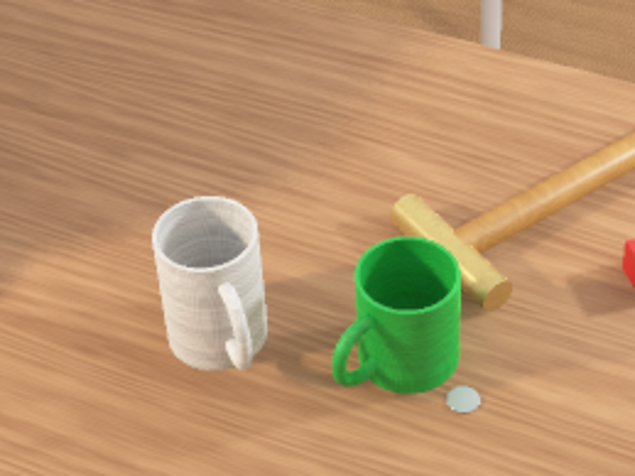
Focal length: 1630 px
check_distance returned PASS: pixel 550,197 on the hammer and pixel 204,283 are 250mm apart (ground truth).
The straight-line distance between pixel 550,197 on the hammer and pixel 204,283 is 250mm.
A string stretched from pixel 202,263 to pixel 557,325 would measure 221mm.
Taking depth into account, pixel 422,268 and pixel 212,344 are 133mm apart.
